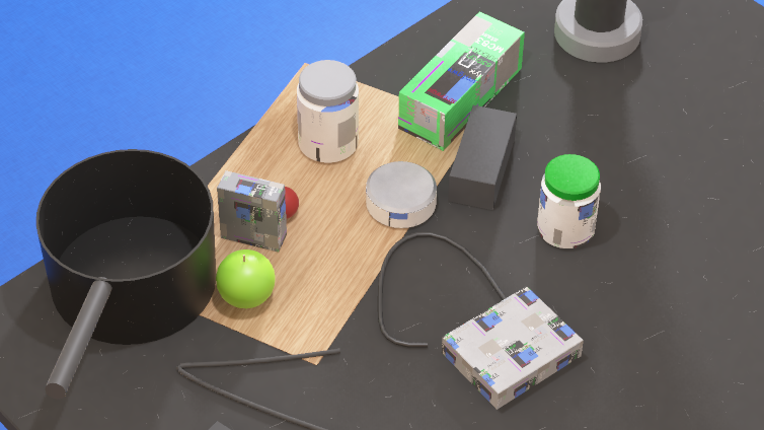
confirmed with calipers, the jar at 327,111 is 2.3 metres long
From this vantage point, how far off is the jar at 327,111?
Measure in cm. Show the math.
2.3 metres can't be right, so I'll go by the picture.
Actual span ≈ 12.7 cm
Opposite edges: (327, 60), (327, 161)
Span in pixels = 161 - 60 = 101 px
Focal length ≈ 1820 px
Depth = focal length · actual span / span in pixels = 1820 · 12.7 / 101 = 228.9 cm
